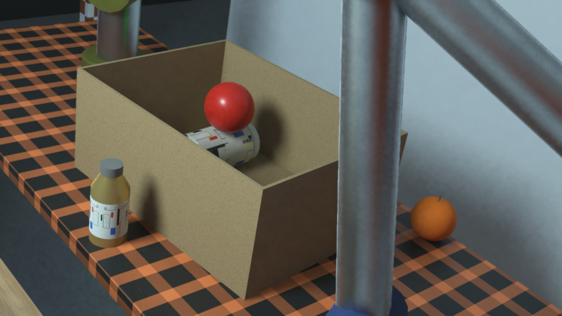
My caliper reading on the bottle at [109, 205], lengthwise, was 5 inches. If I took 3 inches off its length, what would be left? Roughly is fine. 2 inches
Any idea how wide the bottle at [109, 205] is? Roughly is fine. 2 inches
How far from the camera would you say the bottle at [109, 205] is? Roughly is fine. 40 inches
